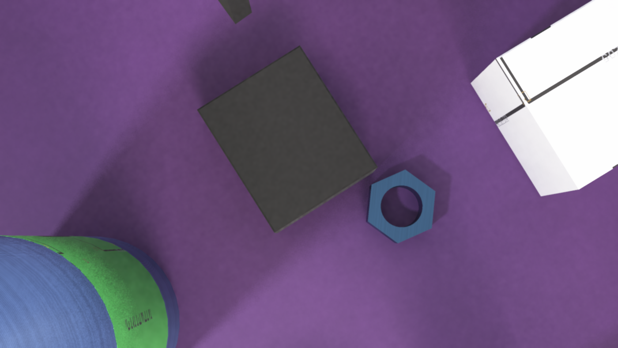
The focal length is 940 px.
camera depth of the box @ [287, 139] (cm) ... 44.5
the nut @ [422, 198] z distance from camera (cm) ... 46.7
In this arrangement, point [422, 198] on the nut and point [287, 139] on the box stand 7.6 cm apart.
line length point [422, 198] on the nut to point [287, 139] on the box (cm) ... 7.6
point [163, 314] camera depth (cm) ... 43.2
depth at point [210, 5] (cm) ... 49.3
